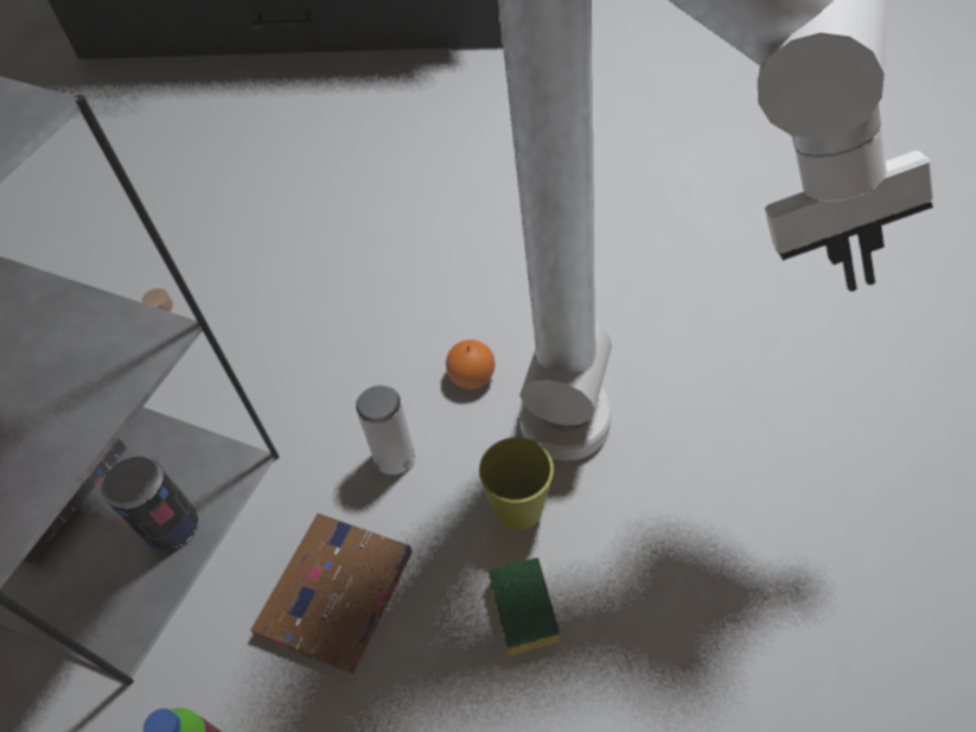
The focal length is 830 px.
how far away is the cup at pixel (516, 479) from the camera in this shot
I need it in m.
~1.038m

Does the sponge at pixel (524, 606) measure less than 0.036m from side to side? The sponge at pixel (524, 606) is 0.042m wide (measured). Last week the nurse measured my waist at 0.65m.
no

